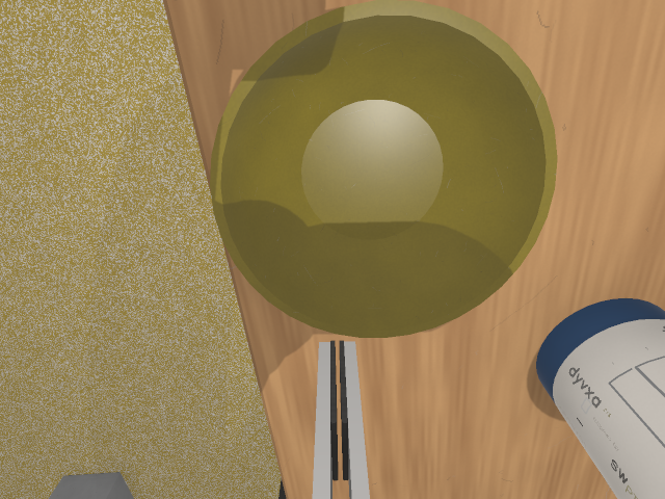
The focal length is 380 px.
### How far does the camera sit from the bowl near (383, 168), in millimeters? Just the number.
133

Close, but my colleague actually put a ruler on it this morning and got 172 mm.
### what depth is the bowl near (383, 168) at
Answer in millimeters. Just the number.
172

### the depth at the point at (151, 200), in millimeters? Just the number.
1385

